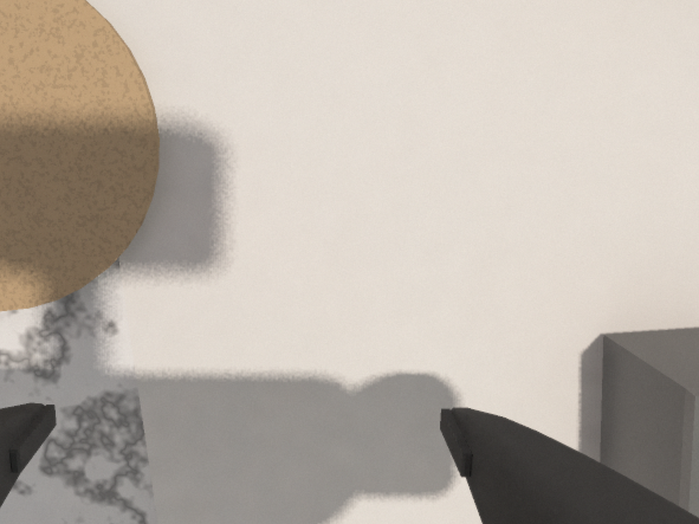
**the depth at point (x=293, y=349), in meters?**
0.18 m

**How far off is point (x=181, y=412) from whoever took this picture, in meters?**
0.18 m

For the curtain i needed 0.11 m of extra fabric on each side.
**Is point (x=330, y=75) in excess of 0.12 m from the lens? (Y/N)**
Y

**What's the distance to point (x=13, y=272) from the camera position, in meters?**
0.16 m

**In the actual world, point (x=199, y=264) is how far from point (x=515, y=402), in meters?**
0.1 m

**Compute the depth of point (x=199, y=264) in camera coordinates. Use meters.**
0.17 m

